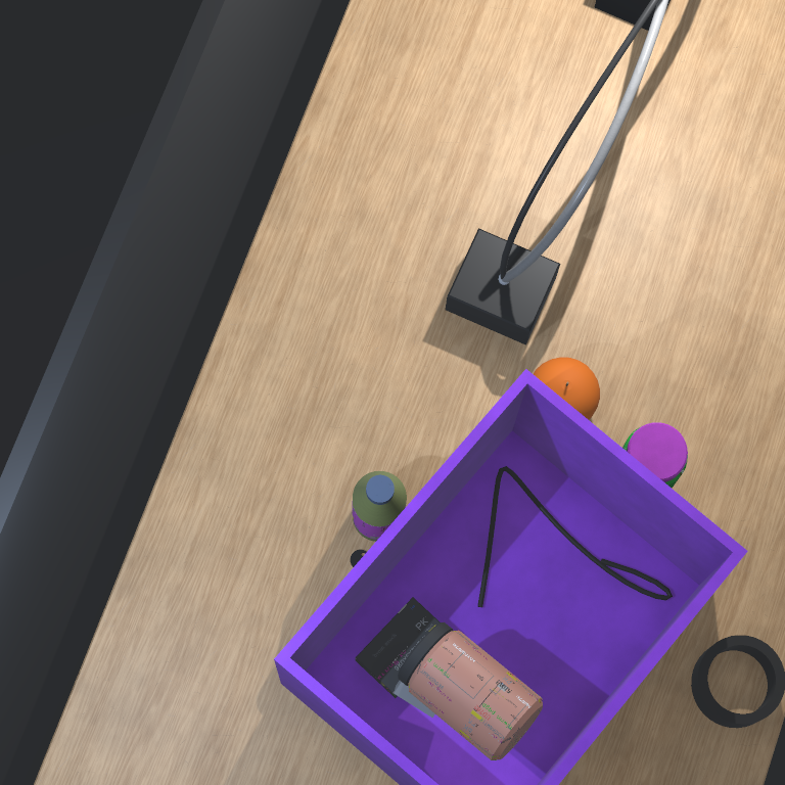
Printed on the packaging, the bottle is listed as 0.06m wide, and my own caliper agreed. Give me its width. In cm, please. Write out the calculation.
True size = 6.0 cm (given)
So the width is 6.0 cm.
